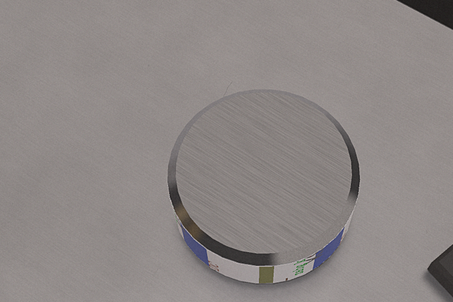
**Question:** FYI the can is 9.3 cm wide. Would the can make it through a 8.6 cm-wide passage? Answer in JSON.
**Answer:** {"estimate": false}

